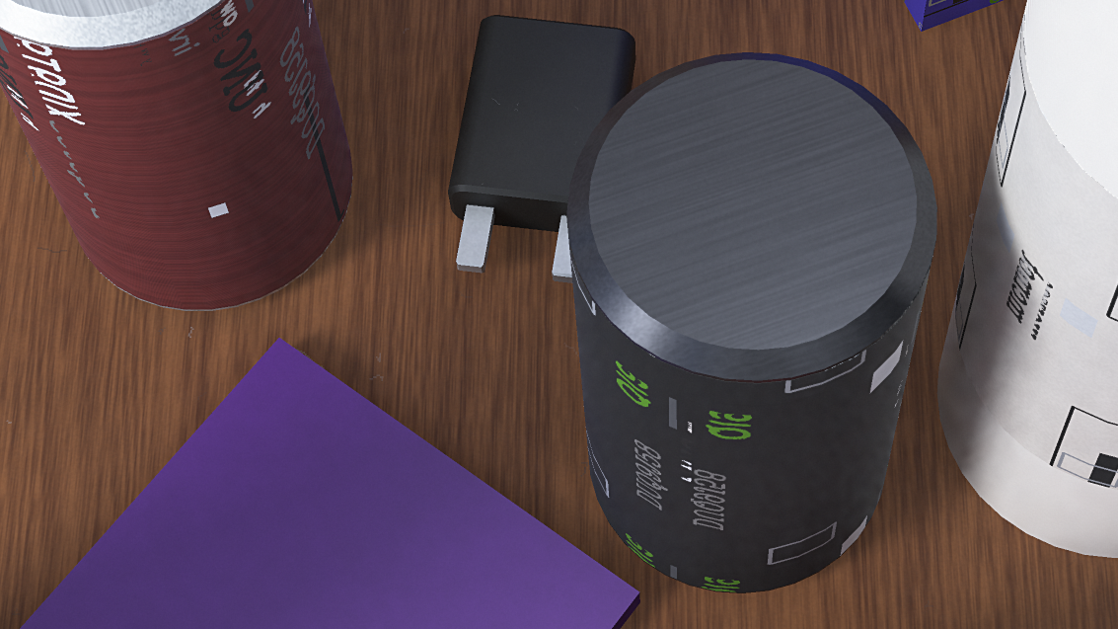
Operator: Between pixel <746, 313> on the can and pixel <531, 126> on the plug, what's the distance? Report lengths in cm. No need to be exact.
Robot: 15 cm.
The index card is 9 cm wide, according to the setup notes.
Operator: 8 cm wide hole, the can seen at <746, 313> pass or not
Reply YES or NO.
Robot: YES.
